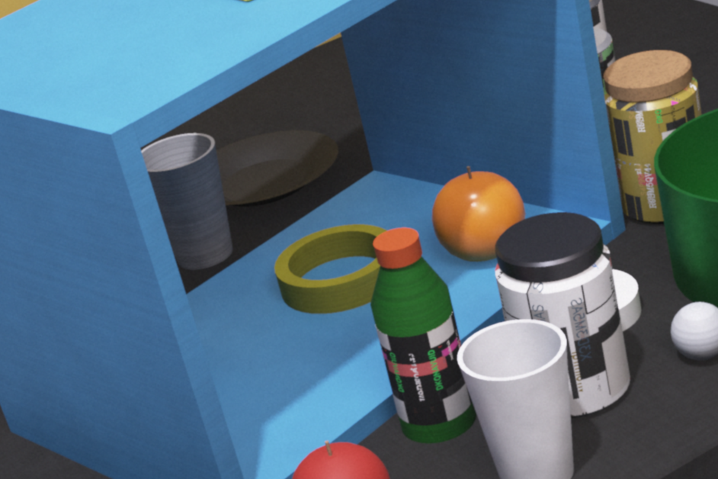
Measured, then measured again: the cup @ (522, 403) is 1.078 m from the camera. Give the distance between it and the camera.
1.078 m
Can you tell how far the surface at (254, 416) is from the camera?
about 1.263 m
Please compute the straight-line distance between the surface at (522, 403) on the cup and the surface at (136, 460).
about 0.315 m
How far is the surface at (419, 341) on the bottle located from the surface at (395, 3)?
about 0.42 m
